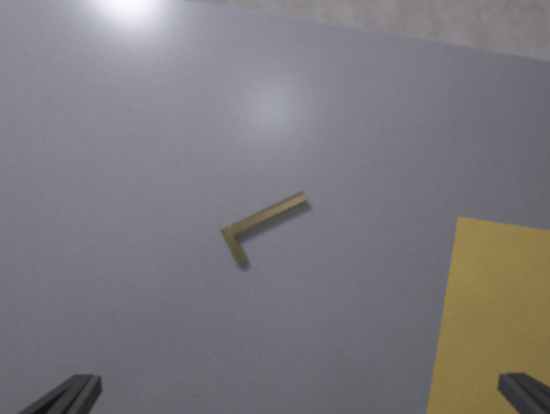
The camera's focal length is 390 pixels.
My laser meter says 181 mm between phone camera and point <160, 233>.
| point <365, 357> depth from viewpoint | 193 mm |
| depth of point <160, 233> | 181 mm |
